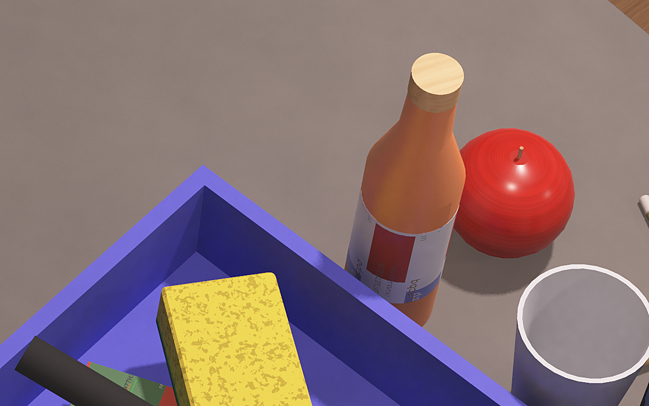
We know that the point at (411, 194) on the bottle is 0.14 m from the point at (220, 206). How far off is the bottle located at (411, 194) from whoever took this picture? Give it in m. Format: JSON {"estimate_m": 1.62}
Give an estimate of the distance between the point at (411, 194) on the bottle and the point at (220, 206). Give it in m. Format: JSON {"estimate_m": 0.14}
